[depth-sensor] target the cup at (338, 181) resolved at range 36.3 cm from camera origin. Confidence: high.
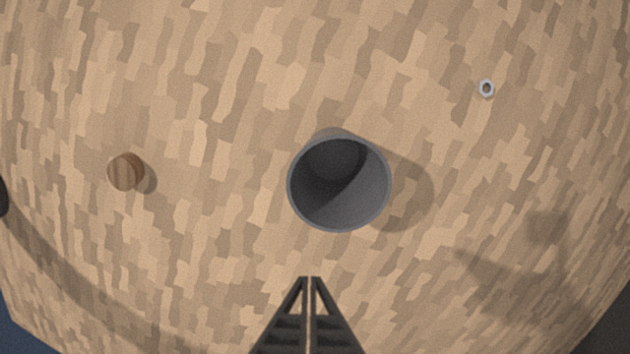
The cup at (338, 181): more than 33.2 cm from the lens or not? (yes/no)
Yes
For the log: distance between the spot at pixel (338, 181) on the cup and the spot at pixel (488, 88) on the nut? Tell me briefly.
Straight line: 21.5 cm.
